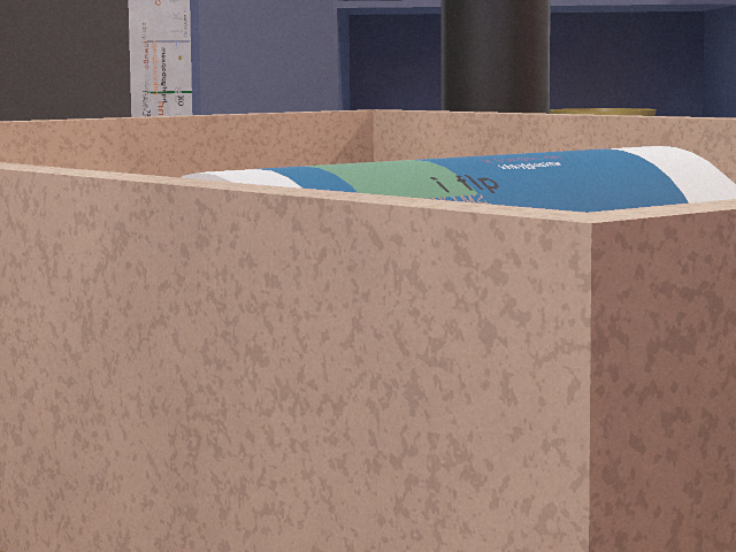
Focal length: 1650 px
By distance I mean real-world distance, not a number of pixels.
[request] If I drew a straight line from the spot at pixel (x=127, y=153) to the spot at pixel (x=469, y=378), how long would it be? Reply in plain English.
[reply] About 40.8 cm apart.
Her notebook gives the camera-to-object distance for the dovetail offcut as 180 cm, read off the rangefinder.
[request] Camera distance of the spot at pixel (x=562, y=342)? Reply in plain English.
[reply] Somewhere near 20.1 cm.
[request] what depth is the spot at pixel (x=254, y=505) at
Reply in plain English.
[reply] It's roughly 25.5 cm from the lens.
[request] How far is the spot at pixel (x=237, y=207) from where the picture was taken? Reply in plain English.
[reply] 25.1 cm or so.
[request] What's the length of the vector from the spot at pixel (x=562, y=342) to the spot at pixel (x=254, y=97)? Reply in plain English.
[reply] Looks like 191.9 cm.
